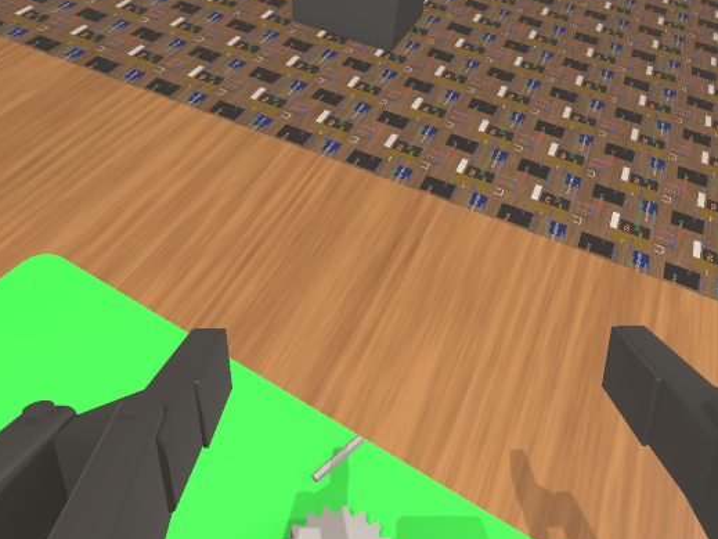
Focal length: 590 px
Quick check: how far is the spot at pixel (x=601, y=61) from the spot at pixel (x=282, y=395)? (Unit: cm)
256
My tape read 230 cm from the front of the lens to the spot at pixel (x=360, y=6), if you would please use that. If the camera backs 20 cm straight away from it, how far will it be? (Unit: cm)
250
